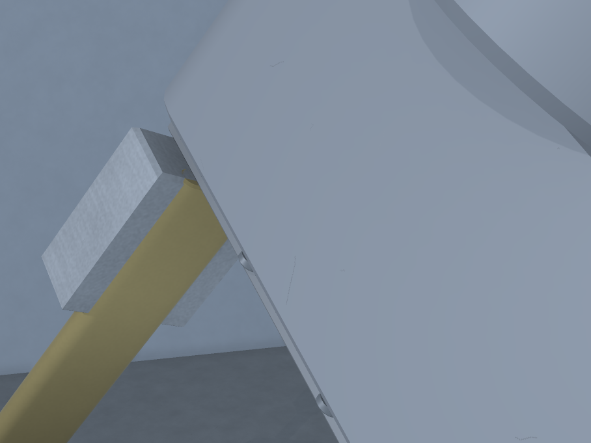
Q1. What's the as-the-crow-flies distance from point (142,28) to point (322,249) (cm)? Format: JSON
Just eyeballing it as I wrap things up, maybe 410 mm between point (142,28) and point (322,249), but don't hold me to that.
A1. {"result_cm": 291.6}

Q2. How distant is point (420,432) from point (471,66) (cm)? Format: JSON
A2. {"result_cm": 5.7}

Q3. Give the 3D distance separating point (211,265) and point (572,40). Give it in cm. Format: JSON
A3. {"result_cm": 12.3}

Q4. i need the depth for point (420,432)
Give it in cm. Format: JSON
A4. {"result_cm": 17.3}

